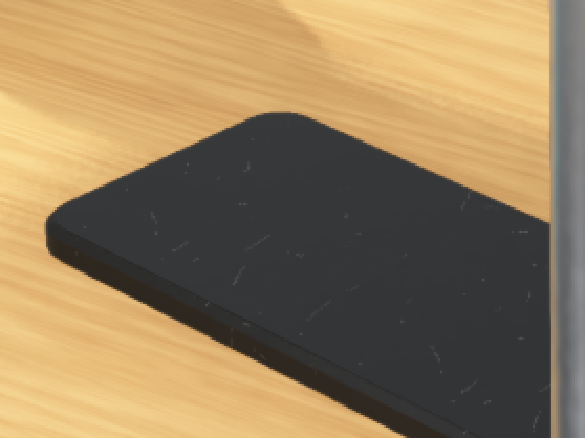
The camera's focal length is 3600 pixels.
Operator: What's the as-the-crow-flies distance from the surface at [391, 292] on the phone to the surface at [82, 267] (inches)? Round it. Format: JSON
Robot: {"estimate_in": 3}
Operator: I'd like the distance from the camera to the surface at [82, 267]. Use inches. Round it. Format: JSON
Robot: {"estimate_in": 30}
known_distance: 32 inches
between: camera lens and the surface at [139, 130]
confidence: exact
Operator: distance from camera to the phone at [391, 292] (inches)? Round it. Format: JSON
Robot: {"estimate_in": 29}
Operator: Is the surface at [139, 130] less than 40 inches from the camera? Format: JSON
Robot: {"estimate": true}
